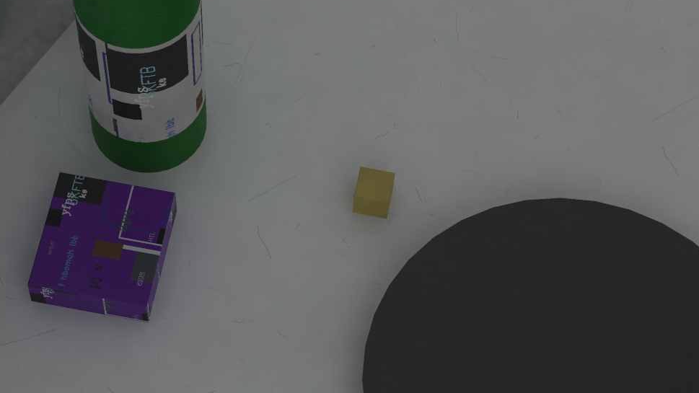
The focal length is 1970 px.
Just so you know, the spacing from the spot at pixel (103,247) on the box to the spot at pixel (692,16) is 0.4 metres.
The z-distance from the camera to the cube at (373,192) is 1.1 metres.
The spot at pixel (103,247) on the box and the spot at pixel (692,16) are 0.4 metres apart.
